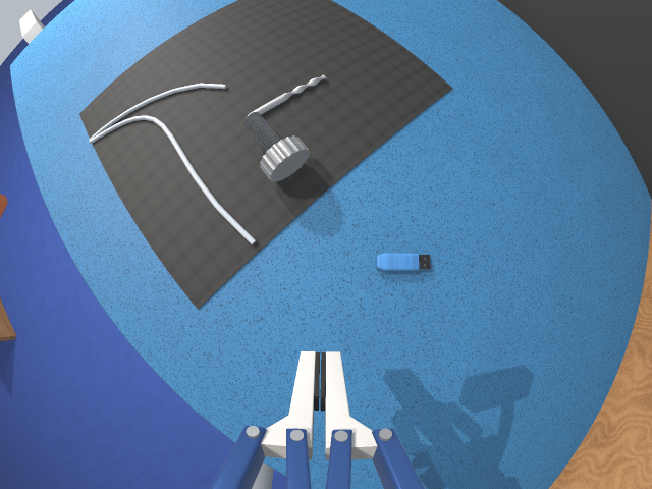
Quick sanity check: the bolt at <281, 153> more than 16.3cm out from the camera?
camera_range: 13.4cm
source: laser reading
No
